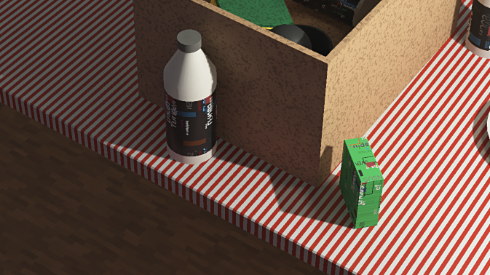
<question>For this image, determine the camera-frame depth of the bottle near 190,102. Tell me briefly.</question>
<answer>Approximately 1.42 m.</answer>
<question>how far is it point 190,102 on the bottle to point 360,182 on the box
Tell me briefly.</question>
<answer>Approximately 0.24 m.</answer>
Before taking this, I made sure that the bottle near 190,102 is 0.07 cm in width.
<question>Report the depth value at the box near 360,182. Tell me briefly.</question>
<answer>About 1.37 m from the camera.</answer>
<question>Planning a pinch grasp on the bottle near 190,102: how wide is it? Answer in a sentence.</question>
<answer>About 0.07 m, going by the photo. Is 0.07 cm a typo?</answer>
